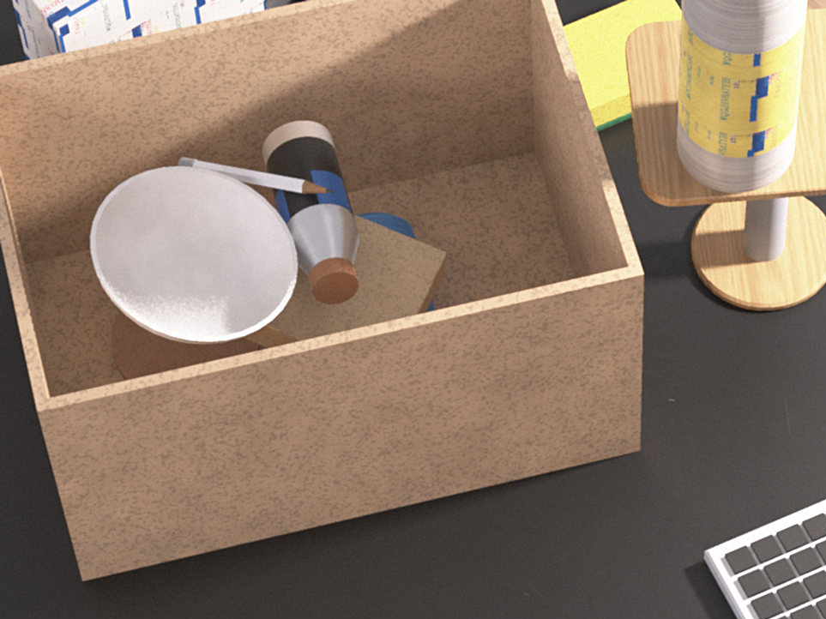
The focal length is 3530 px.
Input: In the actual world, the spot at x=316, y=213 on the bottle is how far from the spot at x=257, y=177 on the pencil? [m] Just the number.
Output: 0.05
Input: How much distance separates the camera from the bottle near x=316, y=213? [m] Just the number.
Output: 2.26
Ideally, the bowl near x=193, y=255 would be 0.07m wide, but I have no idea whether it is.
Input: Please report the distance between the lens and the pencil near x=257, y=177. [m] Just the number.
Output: 2.28
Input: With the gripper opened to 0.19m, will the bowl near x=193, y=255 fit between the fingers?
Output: Yep.
